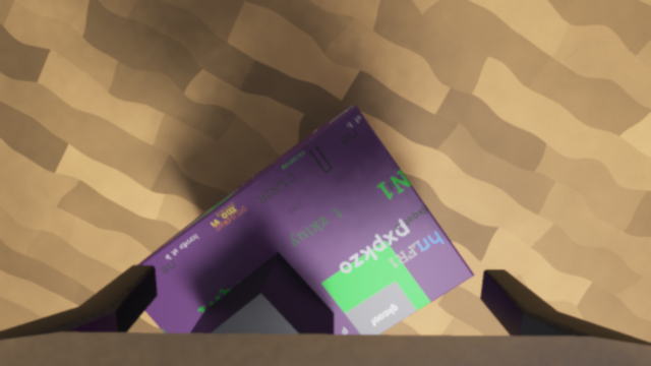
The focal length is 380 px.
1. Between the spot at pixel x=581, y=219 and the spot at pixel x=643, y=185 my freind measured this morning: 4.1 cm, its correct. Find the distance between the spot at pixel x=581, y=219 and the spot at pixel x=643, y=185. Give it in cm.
4.1 centimetres
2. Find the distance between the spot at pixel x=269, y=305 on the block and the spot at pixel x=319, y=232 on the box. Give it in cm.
3.9 centimetres
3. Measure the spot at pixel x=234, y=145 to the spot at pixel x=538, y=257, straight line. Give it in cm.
20.8 centimetres
